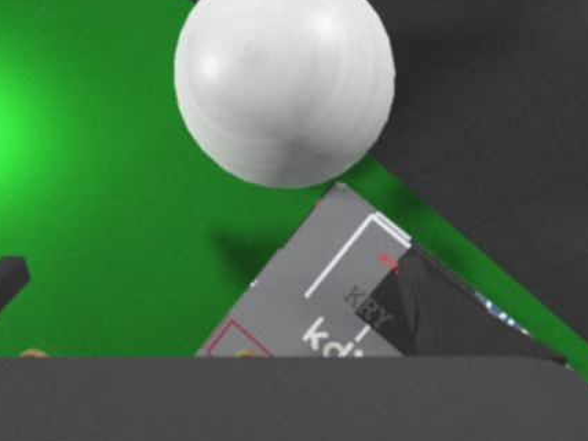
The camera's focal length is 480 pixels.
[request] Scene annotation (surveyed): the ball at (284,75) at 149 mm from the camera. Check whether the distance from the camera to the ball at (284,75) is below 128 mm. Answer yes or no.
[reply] No.
